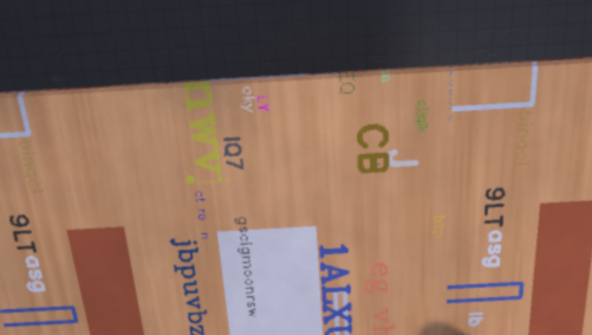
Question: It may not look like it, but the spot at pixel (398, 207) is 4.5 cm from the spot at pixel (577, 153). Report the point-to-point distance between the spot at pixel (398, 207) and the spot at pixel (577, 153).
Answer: It's 4.5 cm.

